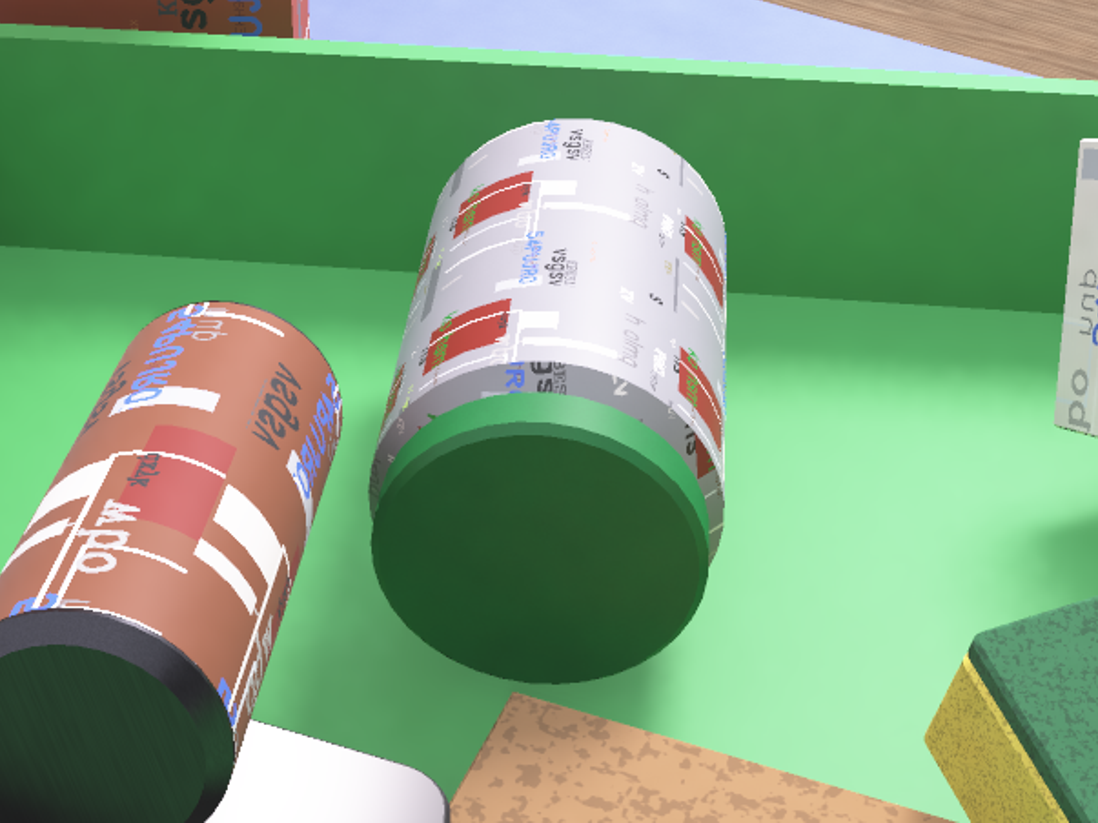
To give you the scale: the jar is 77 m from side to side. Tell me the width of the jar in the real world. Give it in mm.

About 77 millimeters, going by the photo. Is 77 m a typo?

